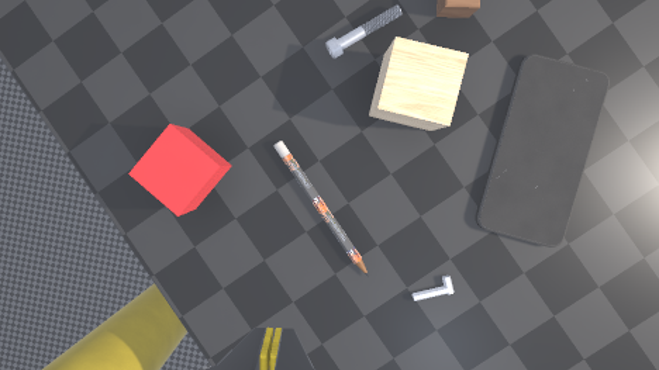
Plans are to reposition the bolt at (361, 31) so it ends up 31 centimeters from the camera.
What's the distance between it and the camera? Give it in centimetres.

37 centimeters

